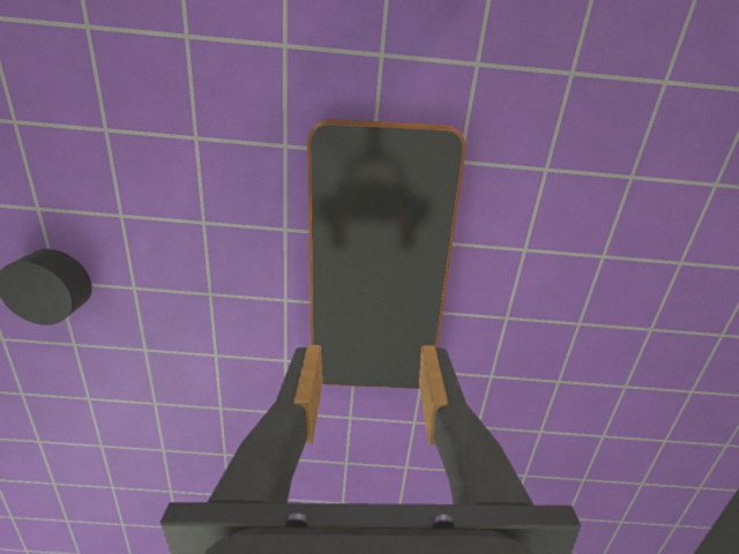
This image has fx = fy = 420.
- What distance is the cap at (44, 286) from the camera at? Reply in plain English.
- Depth: 0.225 metres.
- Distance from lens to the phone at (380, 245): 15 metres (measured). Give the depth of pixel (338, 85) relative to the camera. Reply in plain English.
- 0.198 metres.
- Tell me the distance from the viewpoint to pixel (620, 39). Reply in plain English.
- 0.188 metres from the camera.
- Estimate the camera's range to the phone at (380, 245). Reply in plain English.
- Roughly 0.224 metres. The 15 metres figure must have the wrong number or unit.
